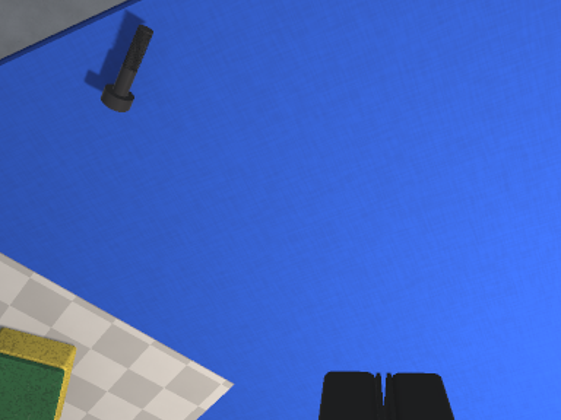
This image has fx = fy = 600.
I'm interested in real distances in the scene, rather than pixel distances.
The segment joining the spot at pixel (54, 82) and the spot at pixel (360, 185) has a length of 0.22 meters.
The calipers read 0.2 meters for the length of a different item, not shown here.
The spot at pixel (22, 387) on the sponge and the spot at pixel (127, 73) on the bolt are 0.28 meters apart.
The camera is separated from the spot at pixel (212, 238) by 0.46 meters.
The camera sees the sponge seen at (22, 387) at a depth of 0.5 meters.
